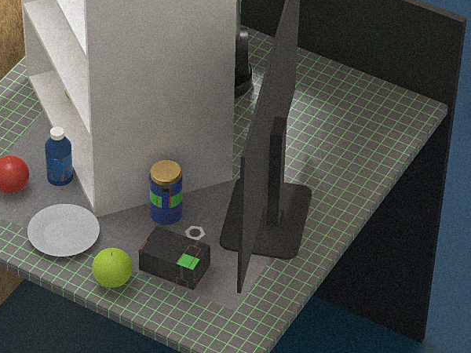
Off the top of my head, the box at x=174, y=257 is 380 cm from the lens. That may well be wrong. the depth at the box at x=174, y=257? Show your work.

Actual size ≈ 14.2 cm
Opposite edges: (142, 245), (206, 269)
Size in pixels = √((206 − 142)² + (269 − 245)²) = 68 px
Focal length ≈ 1920 px
Depth = focal length × actual size / size in pixels = 1920 × 14.2 / 68 = 400.9 cm
